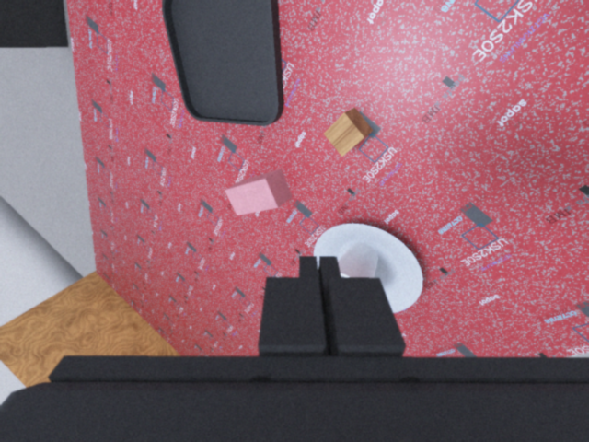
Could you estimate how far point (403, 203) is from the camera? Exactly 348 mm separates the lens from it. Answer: 348 mm
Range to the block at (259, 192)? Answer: 404 mm
